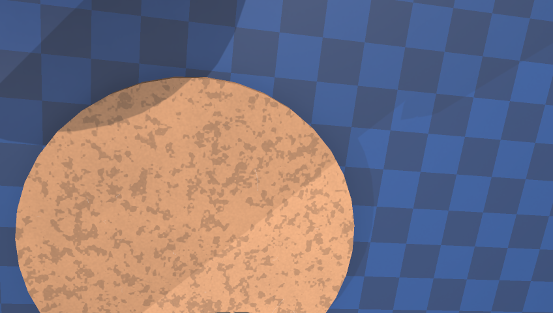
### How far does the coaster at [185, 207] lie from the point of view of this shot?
The coaster at [185, 207] sits about 13 cm away.

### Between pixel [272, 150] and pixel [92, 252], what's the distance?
6 cm or so.

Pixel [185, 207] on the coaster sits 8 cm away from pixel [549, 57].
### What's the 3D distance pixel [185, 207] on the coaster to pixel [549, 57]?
It comes to 8 cm.

